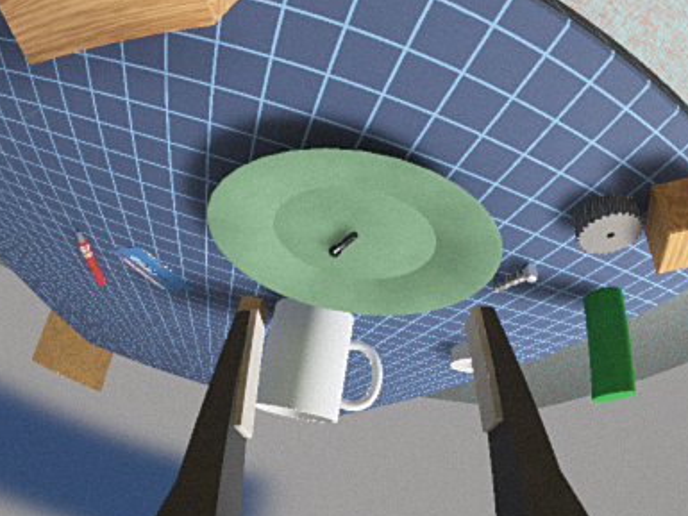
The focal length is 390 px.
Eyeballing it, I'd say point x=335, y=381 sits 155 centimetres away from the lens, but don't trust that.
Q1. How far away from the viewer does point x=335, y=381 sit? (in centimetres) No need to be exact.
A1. Roughly 34 centimetres.

